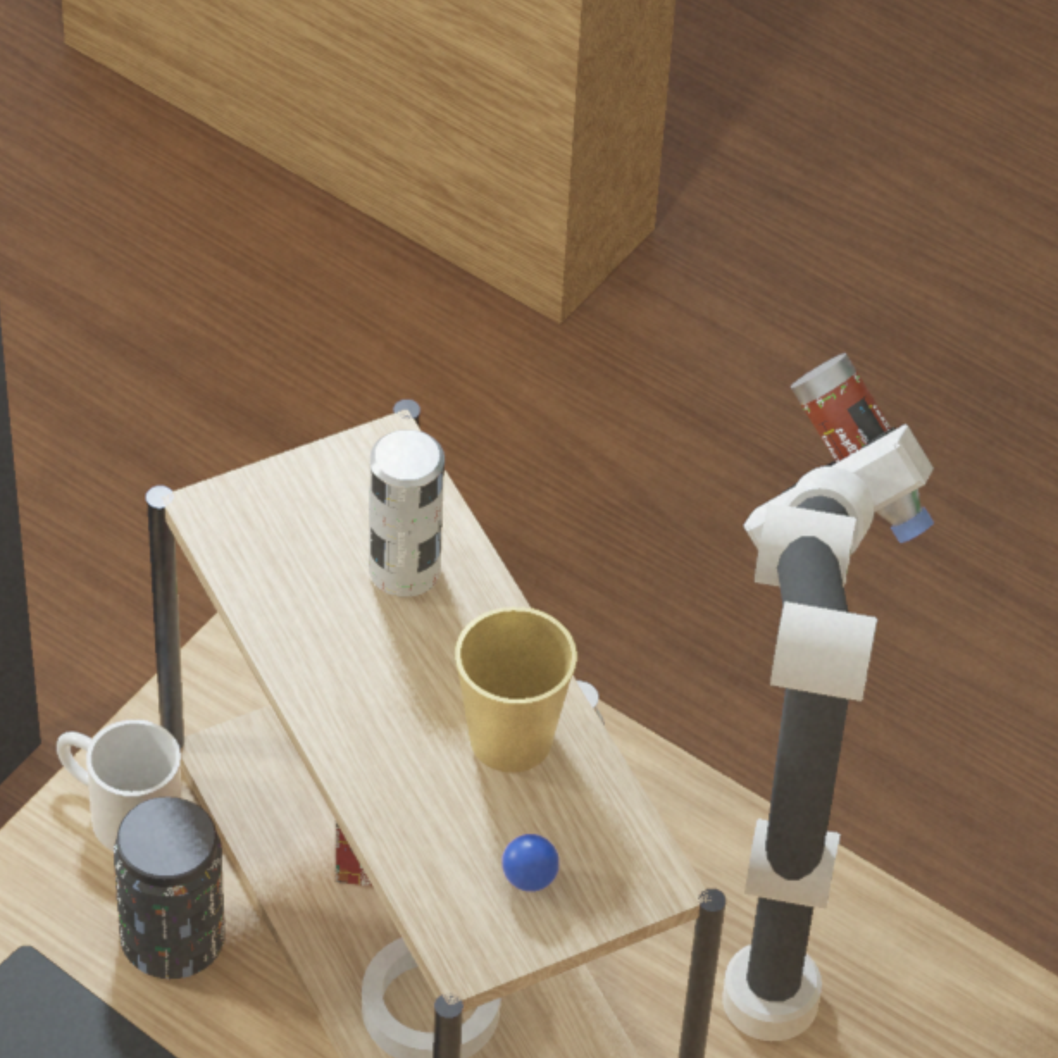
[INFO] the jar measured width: 0.08 meters.
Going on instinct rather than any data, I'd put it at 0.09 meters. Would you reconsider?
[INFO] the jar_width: 0.08 meters.
